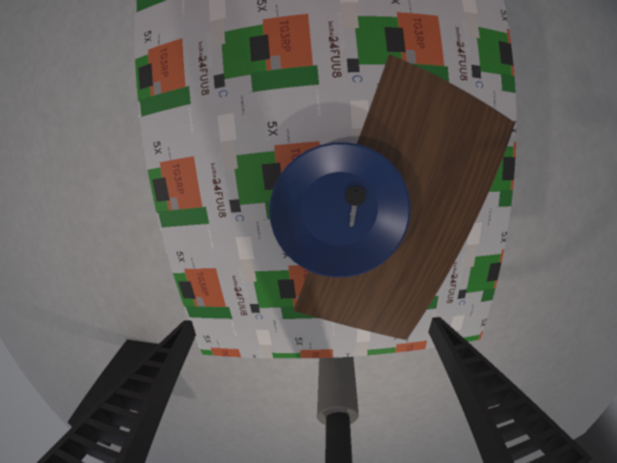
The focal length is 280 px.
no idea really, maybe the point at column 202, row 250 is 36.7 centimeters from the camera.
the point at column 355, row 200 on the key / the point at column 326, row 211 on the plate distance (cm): 4
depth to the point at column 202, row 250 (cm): 40.1
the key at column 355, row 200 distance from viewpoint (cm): 35.5
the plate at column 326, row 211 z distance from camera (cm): 36.6
